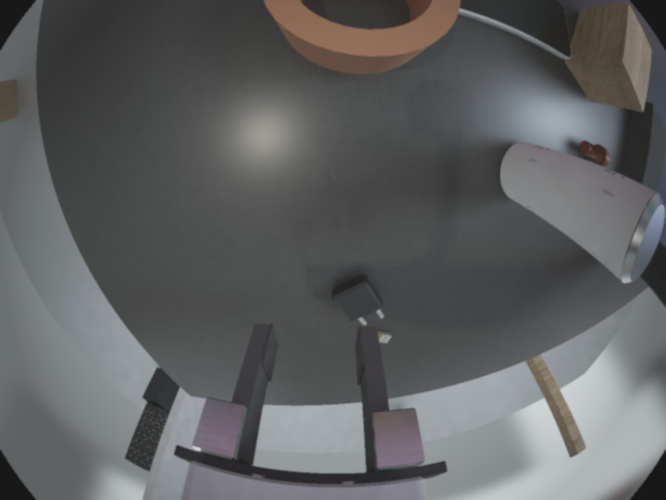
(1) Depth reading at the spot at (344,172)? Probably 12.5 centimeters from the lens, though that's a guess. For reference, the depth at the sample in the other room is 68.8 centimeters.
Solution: 16.8 centimeters.
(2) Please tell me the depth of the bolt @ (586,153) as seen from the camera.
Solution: 12.5 centimeters.
